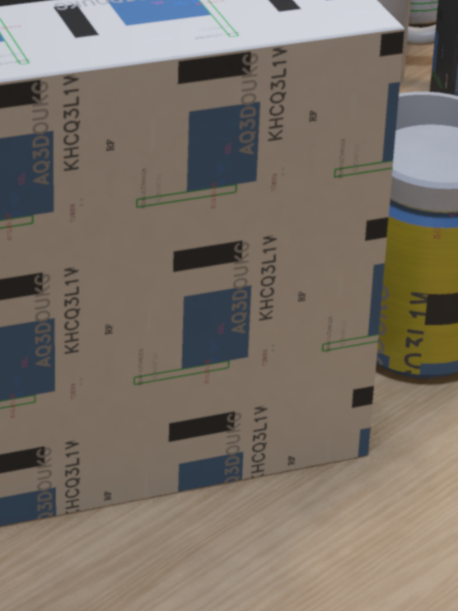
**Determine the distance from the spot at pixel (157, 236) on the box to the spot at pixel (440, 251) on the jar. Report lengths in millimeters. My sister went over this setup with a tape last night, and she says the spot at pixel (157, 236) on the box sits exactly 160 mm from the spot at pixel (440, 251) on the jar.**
160 millimetres

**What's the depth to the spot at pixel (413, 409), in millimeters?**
1002 millimetres

